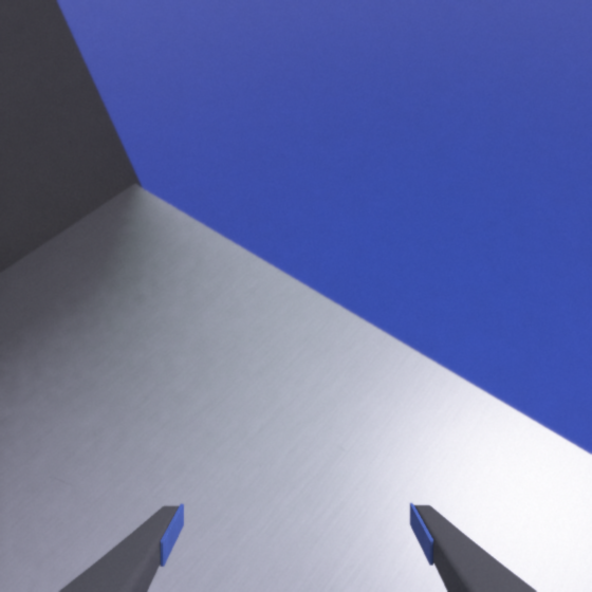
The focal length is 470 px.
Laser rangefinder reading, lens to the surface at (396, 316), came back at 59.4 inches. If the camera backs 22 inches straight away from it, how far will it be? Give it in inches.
81.4 inches.
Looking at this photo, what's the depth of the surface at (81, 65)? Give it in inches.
28.2 inches.
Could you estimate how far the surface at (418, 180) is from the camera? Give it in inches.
75.7 inches.
